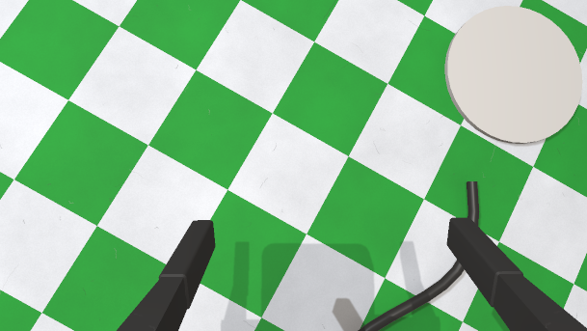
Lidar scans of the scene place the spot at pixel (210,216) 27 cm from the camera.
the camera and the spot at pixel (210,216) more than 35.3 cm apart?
nope
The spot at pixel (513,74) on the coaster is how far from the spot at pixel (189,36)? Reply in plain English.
It comes to 25.7 cm.
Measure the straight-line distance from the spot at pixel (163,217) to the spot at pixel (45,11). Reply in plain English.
Straight line: 17.8 cm.
